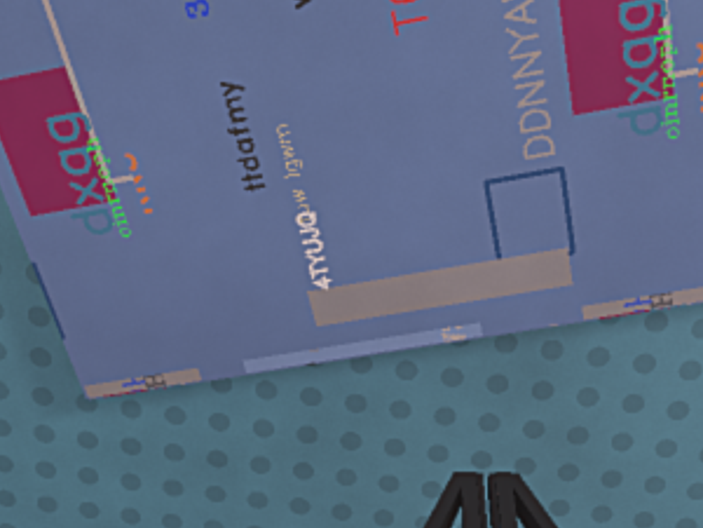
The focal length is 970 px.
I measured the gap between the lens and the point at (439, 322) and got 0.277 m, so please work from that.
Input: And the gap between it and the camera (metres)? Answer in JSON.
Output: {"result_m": 0.277}
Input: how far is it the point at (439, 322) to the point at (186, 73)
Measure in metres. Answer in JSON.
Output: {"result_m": 0.095}
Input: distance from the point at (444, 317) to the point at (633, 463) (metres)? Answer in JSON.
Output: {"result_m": 0.093}
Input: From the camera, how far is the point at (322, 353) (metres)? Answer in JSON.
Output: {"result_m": 0.285}
